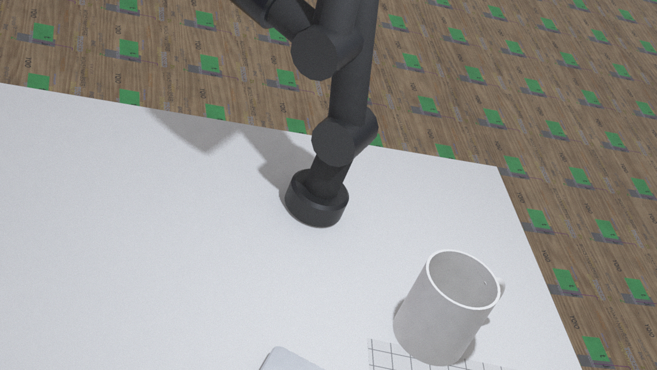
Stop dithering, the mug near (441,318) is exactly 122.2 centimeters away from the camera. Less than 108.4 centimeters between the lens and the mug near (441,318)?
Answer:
no
